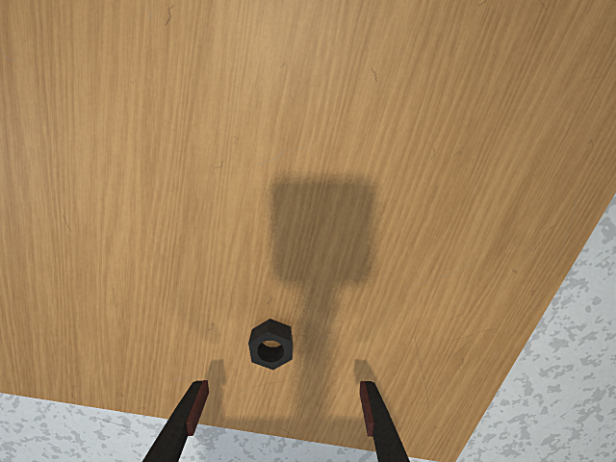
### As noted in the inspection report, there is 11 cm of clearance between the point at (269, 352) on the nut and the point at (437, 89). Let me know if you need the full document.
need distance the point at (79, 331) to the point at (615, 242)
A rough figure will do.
I get 21 cm.

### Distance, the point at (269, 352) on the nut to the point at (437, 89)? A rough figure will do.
You said it's 11 cm.

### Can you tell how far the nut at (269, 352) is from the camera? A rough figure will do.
The camera is 12 cm from the nut at (269, 352).

